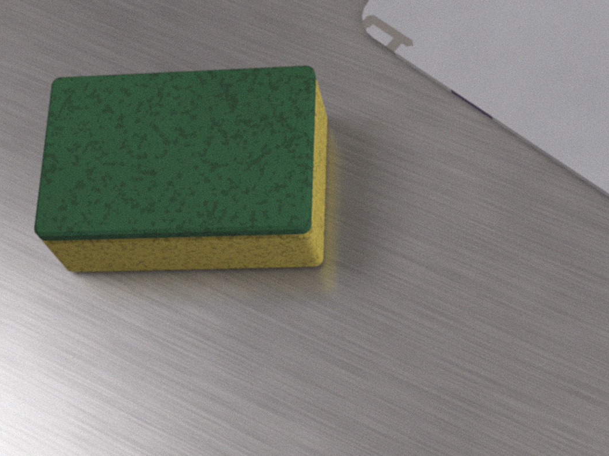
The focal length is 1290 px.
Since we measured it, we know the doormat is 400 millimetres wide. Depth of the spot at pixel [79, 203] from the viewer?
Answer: The spot at pixel [79, 203] is at a depth of 415 millimetres.
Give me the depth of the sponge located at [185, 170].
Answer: Relative to the camera, the sponge located at [185, 170] sits at a depth of 414 millimetres.
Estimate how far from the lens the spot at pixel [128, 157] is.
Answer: Measured from the camera, the spot at pixel [128, 157] is 419 millimetres away.
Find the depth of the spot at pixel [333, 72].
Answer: Seen from the camera, the spot at pixel [333, 72] lies at a depth of 461 millimetres.
